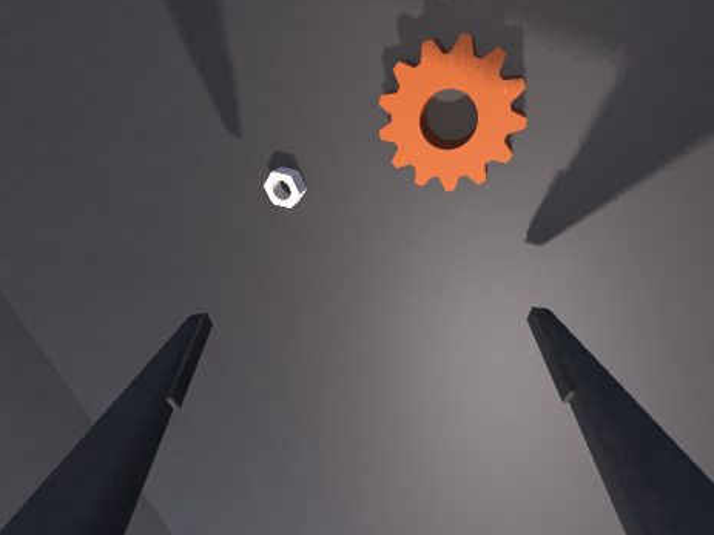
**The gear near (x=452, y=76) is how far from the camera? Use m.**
Seen from the camera, the gear near (x=452, y=76) lies at a depth of 0.094 meters.

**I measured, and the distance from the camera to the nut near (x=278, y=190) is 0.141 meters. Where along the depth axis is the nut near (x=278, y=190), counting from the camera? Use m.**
The range from the camera to the nut near (x=278, y=190) is 0.141 meters.

